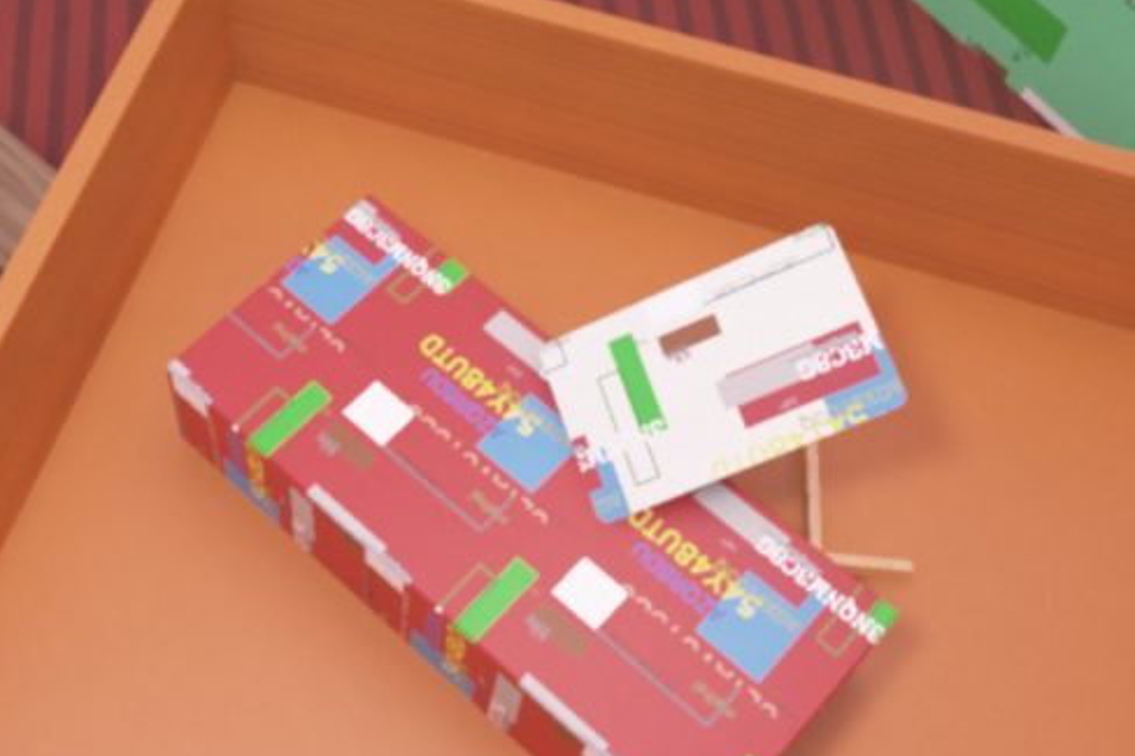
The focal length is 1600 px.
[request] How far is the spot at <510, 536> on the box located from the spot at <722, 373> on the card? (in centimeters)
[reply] 7.1cm
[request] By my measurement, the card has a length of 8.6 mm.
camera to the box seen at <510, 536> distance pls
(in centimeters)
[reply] 42.9cm
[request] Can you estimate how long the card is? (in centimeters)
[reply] About 8.6cm, going by the photo. Is 8.6 mm a typo?
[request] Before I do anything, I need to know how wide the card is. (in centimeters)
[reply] 5.3cm
